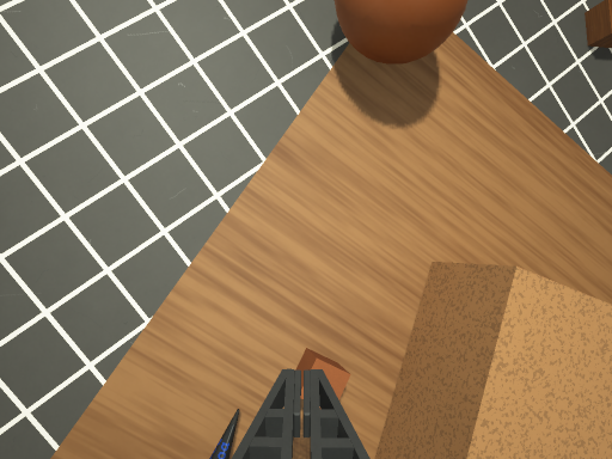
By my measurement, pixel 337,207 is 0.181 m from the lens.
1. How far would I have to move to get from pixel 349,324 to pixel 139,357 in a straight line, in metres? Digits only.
0.093
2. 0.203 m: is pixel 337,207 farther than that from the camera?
No.
